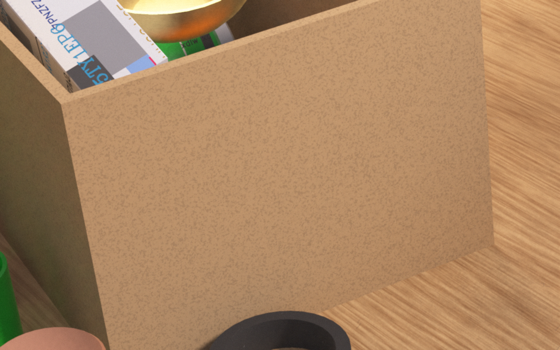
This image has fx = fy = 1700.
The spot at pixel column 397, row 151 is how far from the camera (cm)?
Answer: 116.7 cm
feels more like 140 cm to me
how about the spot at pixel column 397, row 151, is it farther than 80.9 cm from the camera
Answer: yes
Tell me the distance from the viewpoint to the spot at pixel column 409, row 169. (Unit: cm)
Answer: 117.9 cm
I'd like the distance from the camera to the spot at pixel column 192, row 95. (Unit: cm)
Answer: 107.3 cm
